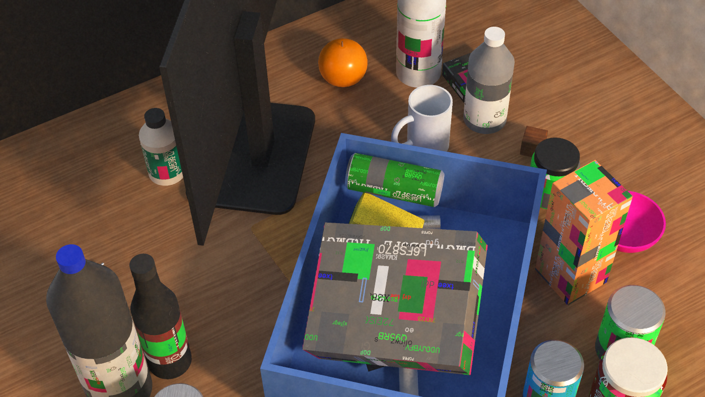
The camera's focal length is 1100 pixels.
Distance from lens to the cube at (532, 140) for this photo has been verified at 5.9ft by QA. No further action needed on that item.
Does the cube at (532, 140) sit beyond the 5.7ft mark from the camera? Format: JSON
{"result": true}

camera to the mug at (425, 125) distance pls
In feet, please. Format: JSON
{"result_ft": 5.8}

